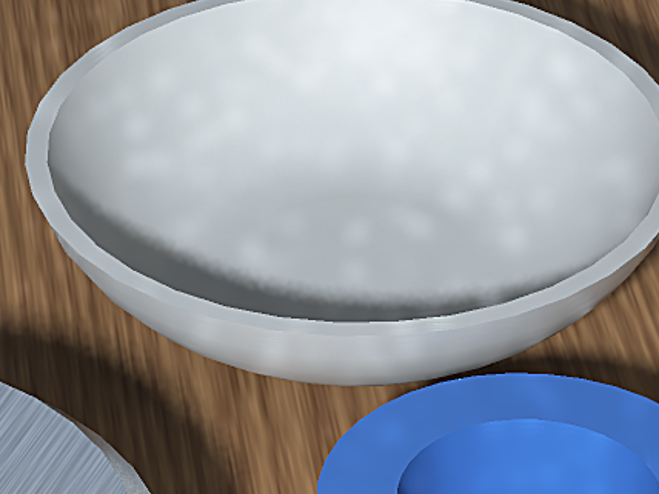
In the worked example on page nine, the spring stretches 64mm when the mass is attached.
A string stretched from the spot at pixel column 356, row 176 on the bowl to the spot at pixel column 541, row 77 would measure 30mm.
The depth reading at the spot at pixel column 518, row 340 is 482mm.
